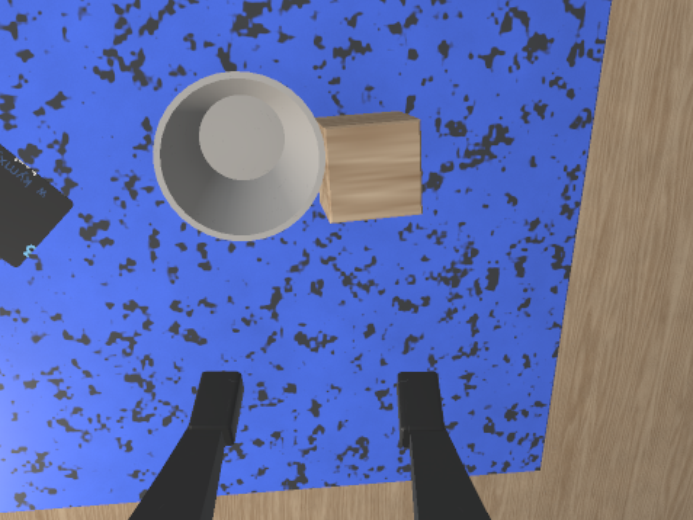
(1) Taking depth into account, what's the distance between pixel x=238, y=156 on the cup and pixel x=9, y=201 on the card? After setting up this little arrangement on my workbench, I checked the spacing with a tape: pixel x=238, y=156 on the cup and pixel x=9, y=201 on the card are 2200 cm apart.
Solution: 2200 cm can't be right. It looks like about 13.2 cm.
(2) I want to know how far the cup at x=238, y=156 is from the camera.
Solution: approx. 35.2 cm
